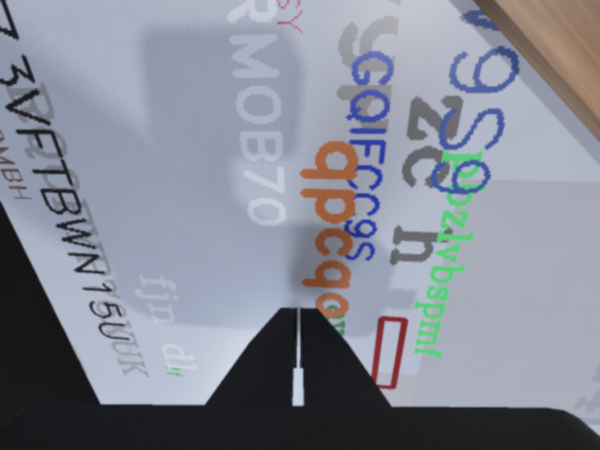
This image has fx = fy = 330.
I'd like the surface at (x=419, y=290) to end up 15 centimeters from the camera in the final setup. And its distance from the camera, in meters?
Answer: 0.13 m.
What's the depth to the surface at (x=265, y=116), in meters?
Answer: 0.105 m.
